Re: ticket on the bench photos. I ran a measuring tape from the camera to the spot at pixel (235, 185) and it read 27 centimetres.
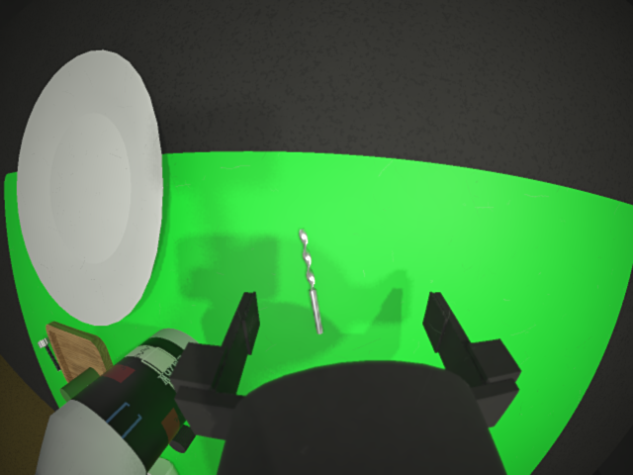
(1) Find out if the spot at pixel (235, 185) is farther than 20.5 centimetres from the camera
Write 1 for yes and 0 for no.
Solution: 1
